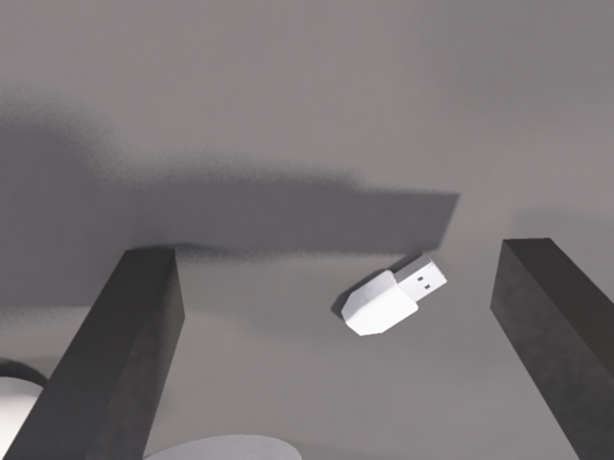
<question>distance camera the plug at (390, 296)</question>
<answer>About 147 millimeters from the camera.</answer>
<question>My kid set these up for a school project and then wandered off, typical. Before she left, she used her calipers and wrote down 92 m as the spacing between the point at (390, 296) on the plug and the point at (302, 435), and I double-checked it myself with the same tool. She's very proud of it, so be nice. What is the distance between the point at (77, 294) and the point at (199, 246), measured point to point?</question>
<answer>They're about 34 millimeters apart.</answer>
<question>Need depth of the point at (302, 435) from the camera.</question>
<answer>Roughly 205 millimeters.</answer>
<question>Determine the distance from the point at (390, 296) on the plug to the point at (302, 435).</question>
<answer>Roughly 92 millimeters. The 92 m figure must have the wrong number or unit.</answer>
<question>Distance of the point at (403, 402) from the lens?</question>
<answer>Roughly 210 millimeters from the viewpoint.</answer>
